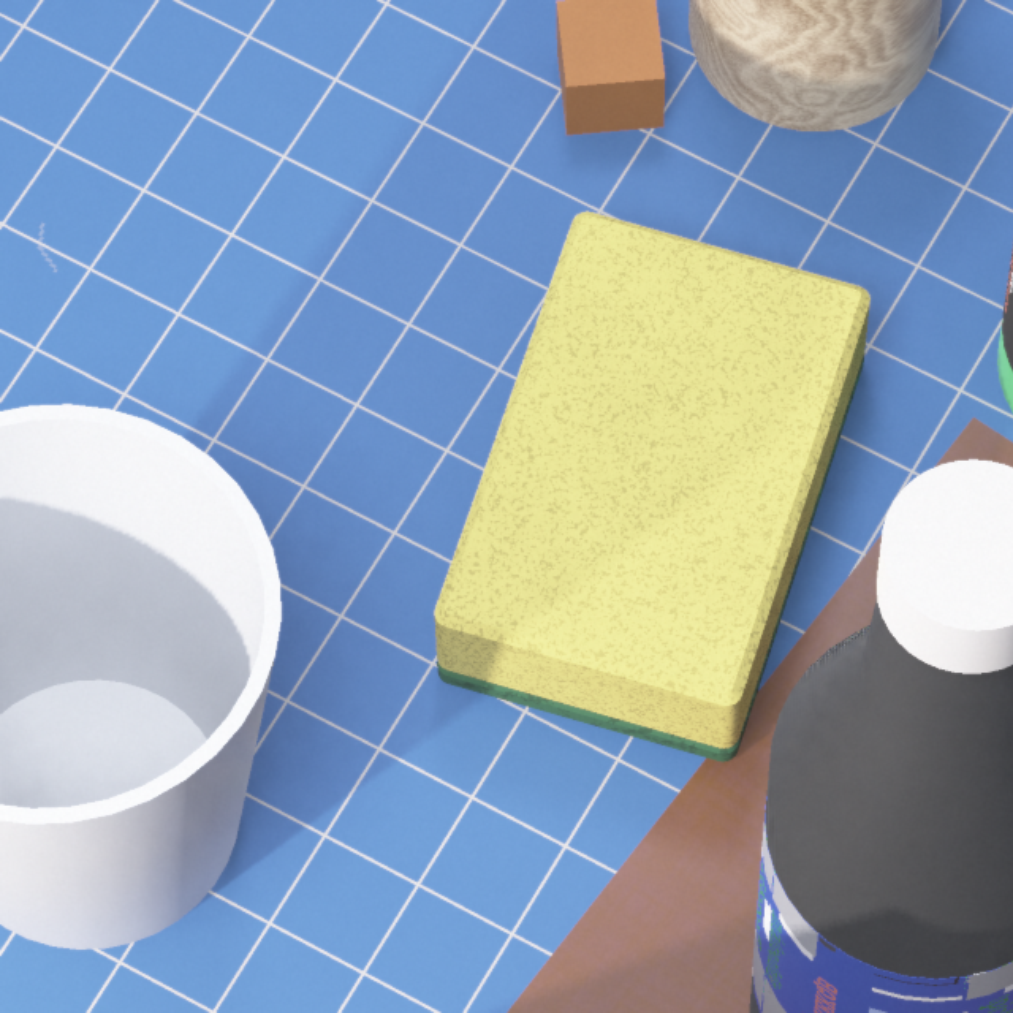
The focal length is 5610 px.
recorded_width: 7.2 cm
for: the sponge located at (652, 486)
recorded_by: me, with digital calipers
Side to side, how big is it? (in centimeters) You said it's 7.2 cm.
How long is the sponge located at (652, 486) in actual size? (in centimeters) It's 11 cm long.
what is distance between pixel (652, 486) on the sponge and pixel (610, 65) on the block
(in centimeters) Straight line: 11.3 cm.
